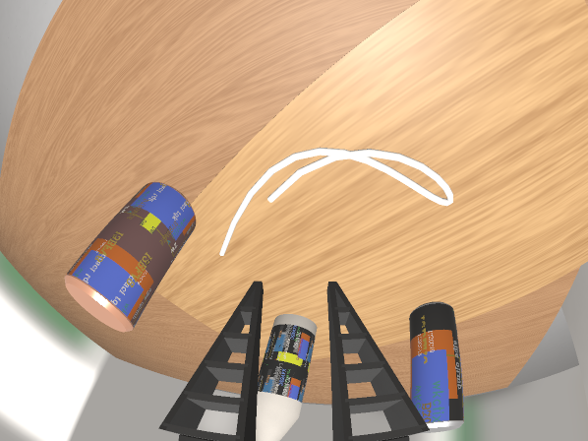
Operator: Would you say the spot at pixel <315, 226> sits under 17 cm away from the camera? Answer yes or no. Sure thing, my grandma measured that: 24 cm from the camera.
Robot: No
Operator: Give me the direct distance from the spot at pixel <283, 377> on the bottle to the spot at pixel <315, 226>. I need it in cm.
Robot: 18.6 cm
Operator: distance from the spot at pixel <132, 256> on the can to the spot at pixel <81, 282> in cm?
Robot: 4.7 cm
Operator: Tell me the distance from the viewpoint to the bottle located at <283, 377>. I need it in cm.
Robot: 28 cm
